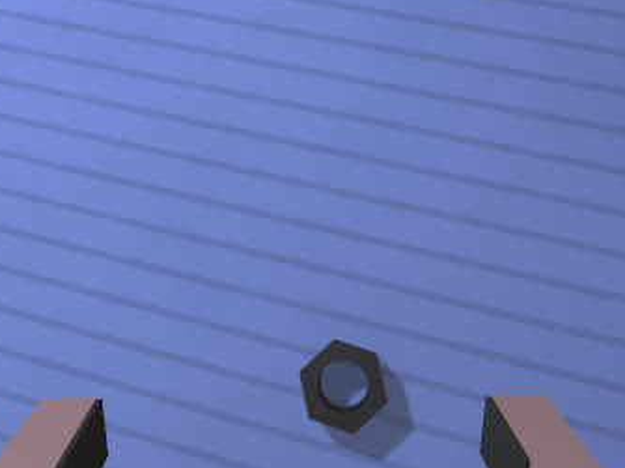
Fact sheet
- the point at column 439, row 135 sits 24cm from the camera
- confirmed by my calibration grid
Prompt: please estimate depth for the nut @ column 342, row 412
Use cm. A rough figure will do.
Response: 21cm

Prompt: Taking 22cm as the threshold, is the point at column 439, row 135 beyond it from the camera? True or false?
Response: True

